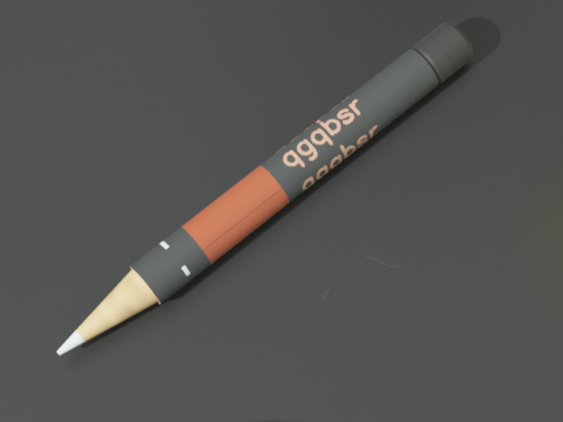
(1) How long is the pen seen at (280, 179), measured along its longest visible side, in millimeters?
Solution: 94 millimetres
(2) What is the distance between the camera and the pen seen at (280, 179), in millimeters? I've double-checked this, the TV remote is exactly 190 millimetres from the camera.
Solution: 329 millimetres
